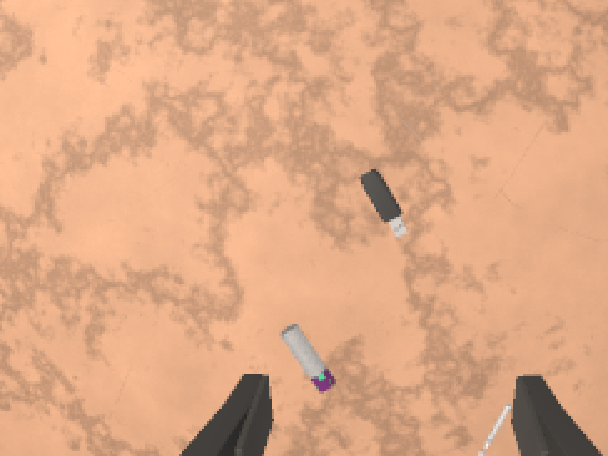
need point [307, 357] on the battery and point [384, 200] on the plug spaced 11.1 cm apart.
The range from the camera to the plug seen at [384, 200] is 36.8 cm.
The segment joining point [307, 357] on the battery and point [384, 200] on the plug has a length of 11.9 cm.
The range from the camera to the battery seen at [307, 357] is 39.7 cm.
